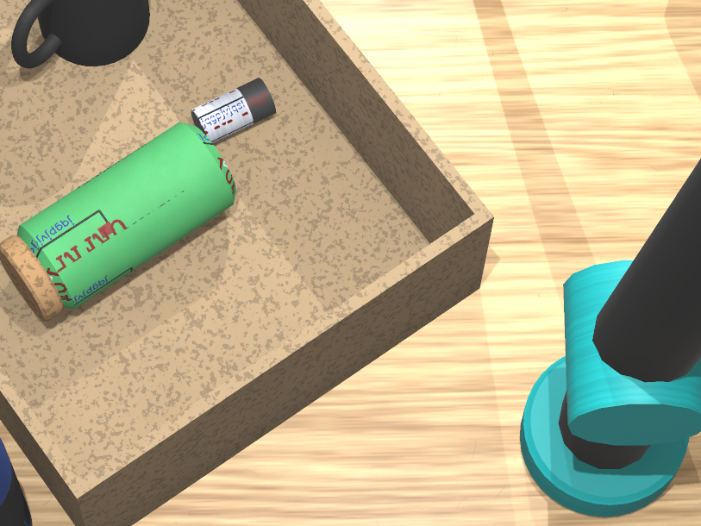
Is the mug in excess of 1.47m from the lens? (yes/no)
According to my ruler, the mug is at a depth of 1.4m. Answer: no
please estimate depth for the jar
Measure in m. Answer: approx. 1.35m
